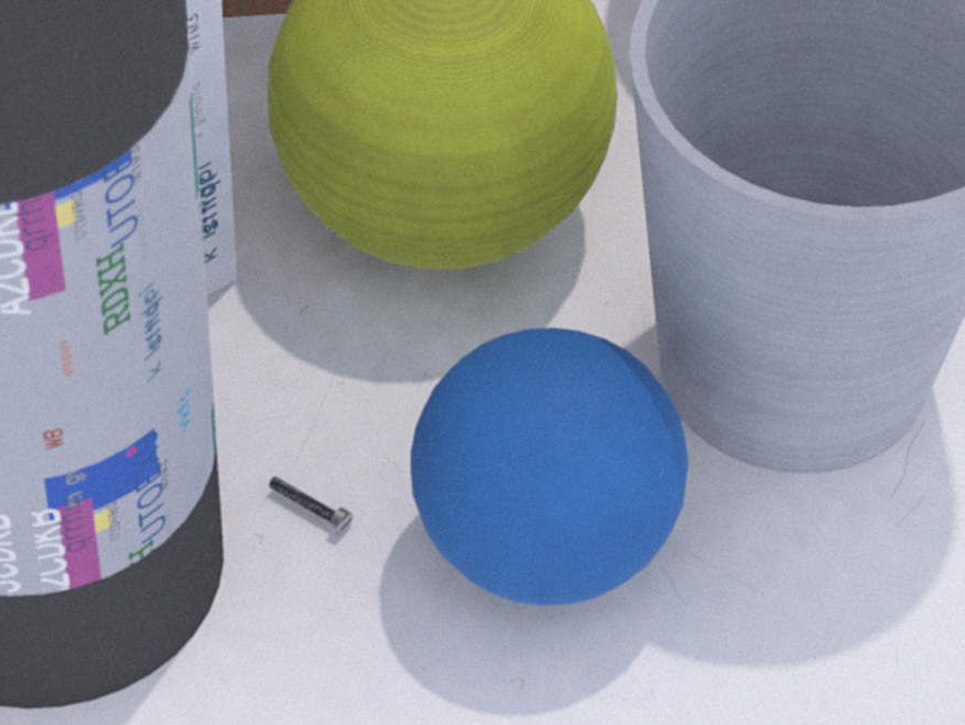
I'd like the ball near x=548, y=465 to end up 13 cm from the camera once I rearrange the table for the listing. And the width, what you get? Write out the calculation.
Depth ≈ 63.3 cm
Edge pixels: (410, 466), (687, 466)
Apparent size = 687 − 410 = 277 px
Focal length ≈ 3150 px
Real size = depth × apparent size ÷ focal length = 63.3 × 277 ÷ 3150 = 5.6 cm
